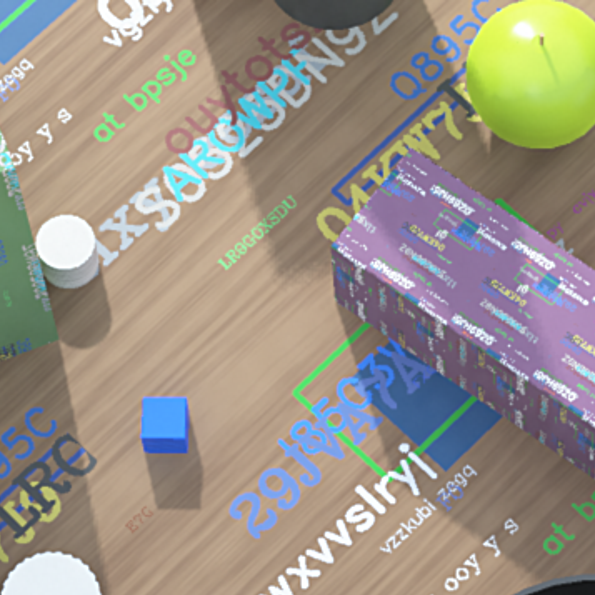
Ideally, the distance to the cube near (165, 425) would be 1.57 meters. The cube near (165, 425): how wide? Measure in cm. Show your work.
Distance from the camera ≈ 194.5 cm
Edge pixels: (142, 425), (187, 425)
Span in pixels = 187 − 142 = 45 px
Focal length ≈ 3830 px
True span = distance from the camera × span in pixels ÷ focal length = 194.5 × 45 ÷ 3830 = 2.3 cm
